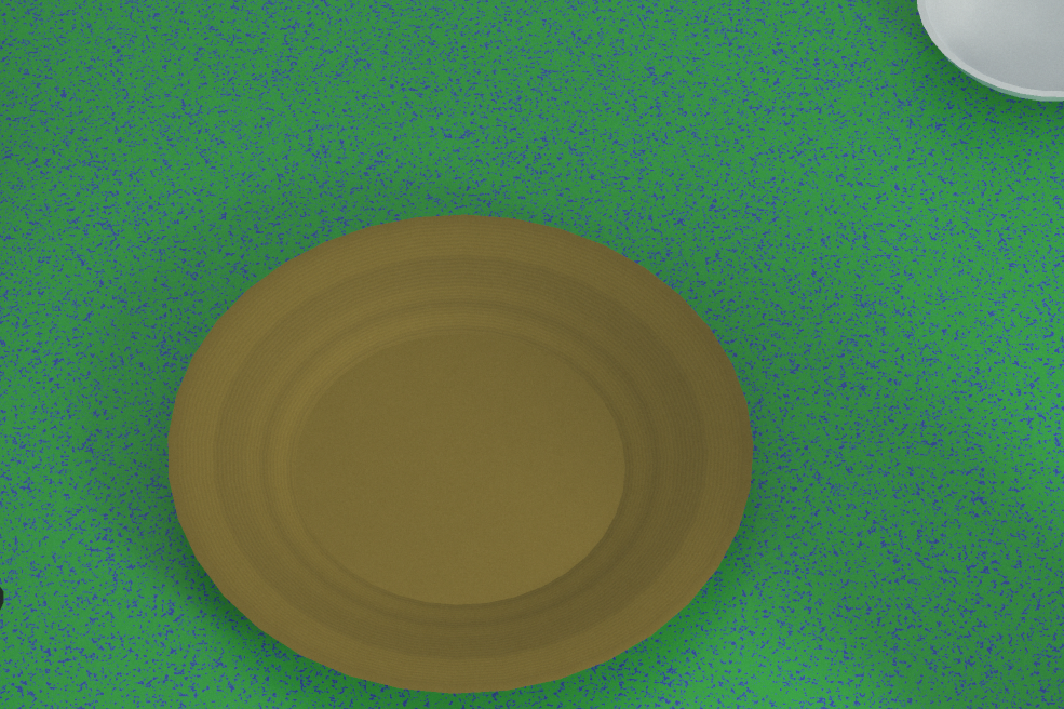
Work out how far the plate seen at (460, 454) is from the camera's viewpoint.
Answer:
Roughly 1097 millimetres from the viewpoint.
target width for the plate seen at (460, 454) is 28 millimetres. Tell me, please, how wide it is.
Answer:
Somewhere near 200 millimetres.
